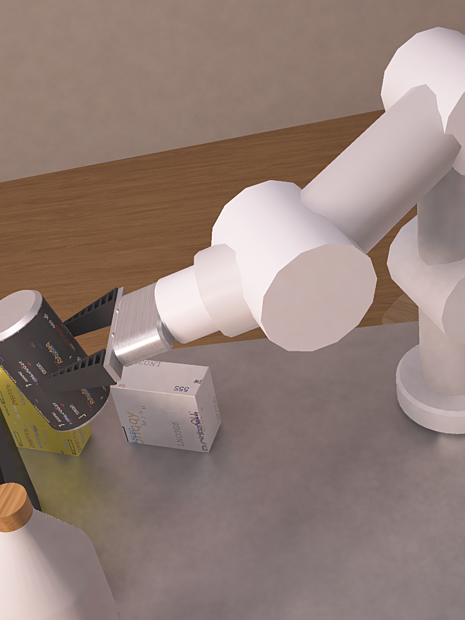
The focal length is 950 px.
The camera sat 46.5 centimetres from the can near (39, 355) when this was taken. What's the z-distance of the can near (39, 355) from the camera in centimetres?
46.5 centimetres
